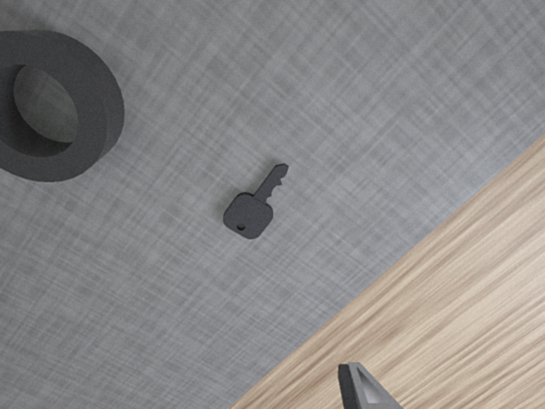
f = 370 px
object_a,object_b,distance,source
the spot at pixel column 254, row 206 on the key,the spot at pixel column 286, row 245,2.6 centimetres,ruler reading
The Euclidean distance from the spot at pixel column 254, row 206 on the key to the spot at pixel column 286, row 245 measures 2.6 centimetres.
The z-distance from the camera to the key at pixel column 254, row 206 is 15.6 centimetres.
